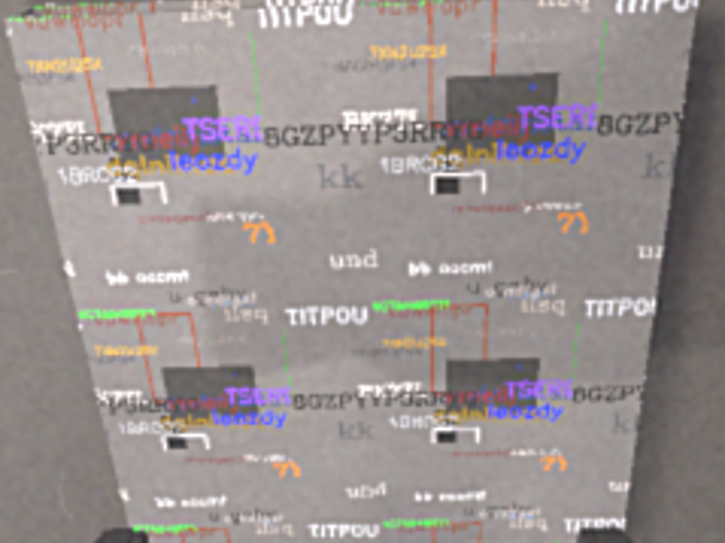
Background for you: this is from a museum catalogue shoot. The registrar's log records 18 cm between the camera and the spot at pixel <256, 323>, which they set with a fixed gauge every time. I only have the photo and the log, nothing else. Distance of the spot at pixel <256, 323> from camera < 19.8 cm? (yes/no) yes
